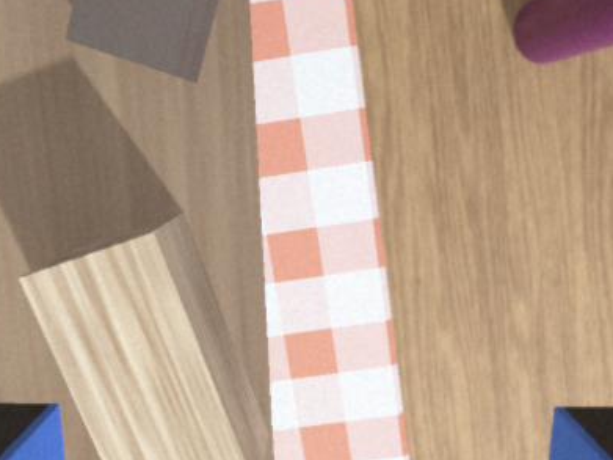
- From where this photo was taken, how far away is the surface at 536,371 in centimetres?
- 96.1 cm.
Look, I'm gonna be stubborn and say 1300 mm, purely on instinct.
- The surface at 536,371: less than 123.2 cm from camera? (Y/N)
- Y.
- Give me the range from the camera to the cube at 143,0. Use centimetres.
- 17.7 cm.
